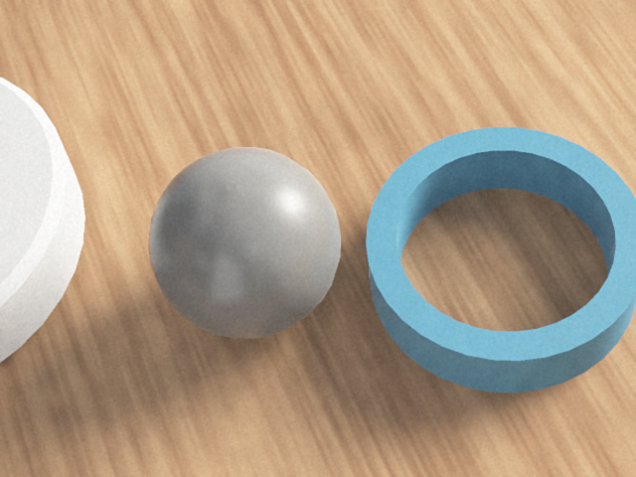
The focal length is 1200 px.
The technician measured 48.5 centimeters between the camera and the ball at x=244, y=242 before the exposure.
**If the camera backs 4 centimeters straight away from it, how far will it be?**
52.5 centimeters.

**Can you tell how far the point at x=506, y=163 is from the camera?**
Around 56.5 centimeters.

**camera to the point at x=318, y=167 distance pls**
Around 59.9 centimeters.

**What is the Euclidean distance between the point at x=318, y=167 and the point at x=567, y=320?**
Around 15.7 centimeters.

